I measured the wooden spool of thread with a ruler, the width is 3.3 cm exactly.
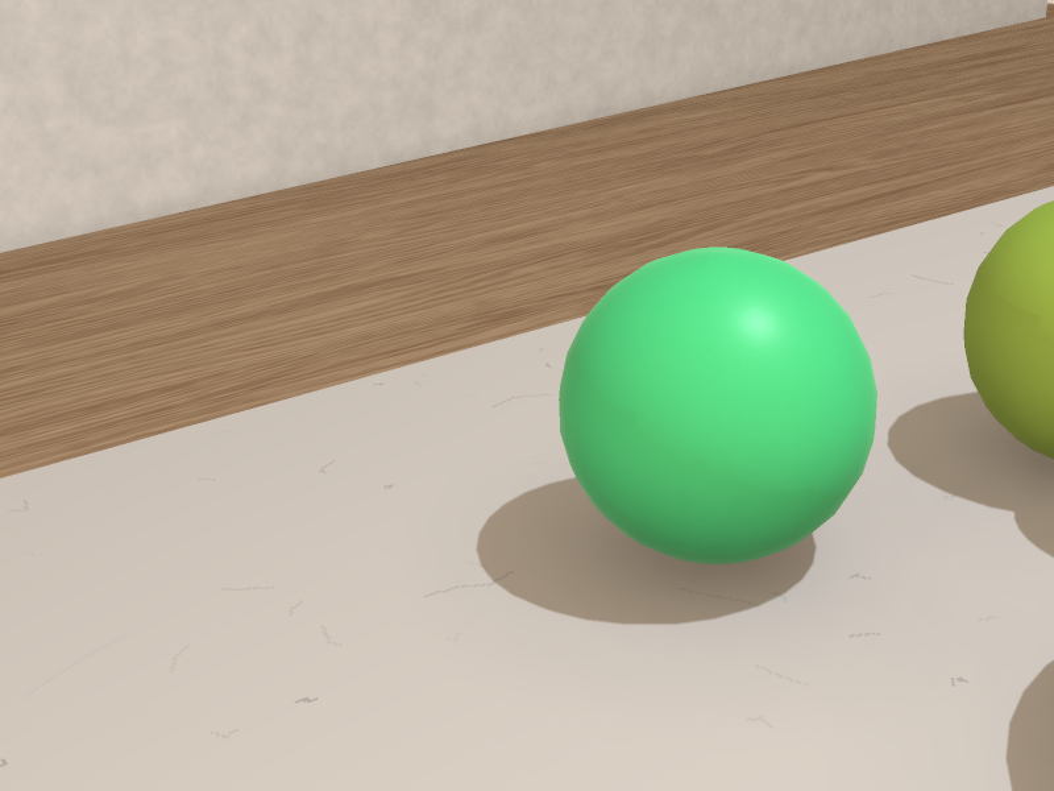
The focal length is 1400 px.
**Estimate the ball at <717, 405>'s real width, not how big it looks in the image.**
5.4 cm.

